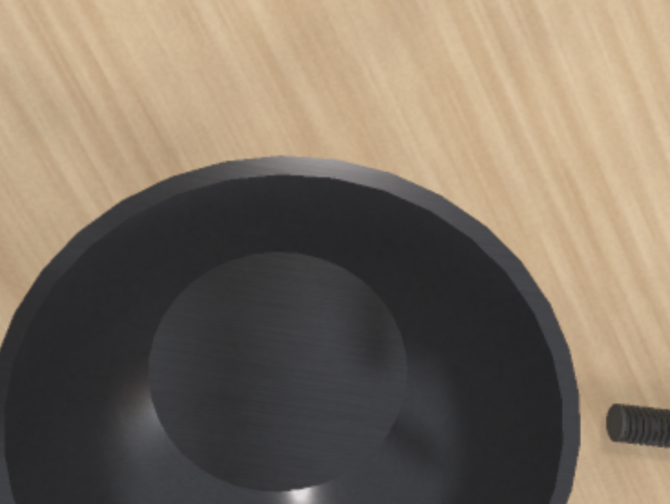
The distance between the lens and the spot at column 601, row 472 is 19.9 centimeters.
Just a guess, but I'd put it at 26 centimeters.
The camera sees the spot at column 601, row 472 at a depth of 19.9 centimeters.
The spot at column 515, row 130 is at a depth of 17.6 centimeters.
